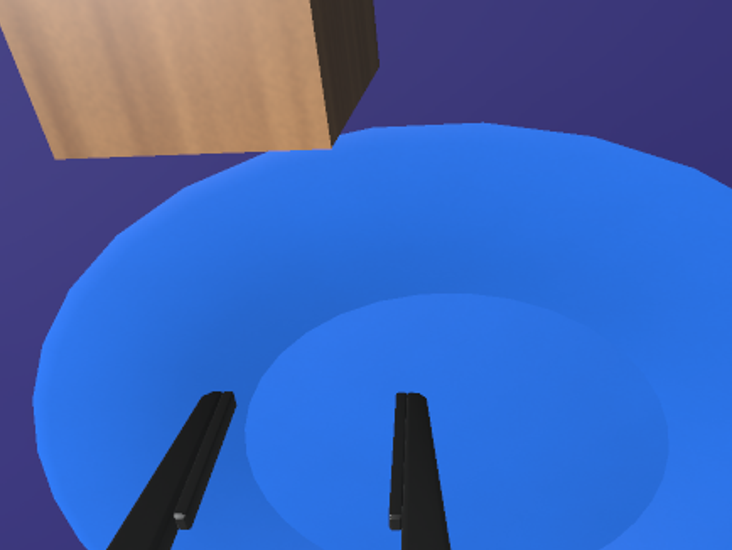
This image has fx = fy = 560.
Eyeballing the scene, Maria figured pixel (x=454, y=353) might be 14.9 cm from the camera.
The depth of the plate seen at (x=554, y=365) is 11.6 cm.
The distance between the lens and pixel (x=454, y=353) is 11.8 cm.
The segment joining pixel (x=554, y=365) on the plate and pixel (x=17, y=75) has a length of 11.5 cm.
